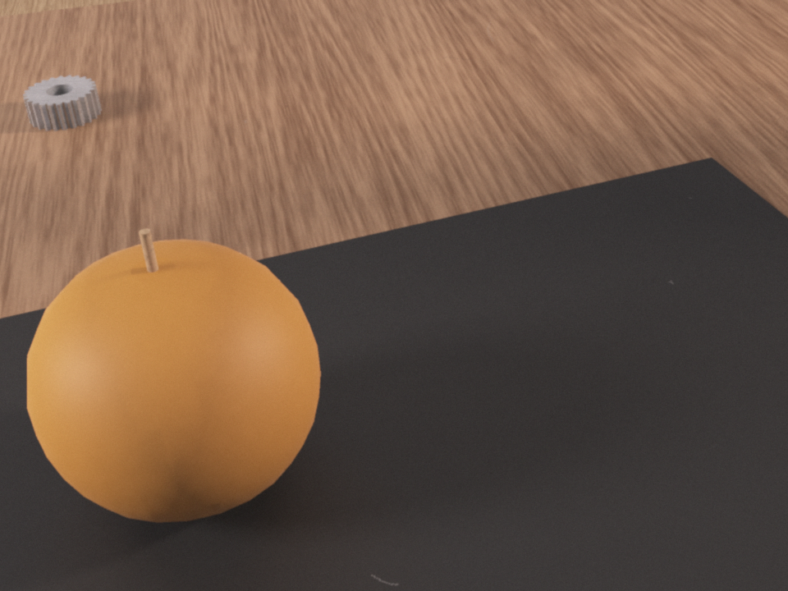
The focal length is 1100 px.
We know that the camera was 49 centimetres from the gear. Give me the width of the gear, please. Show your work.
Depth ≈ 49.0 cm (given)
Opposite edges: (27, 111), (97, 95)
Span in the image = √((97 - 27)² + (111 - 95)²) = 72 px
True span = depth × span in the image / focal length = 49.0 × 72 / 1100 = 3.2 cm
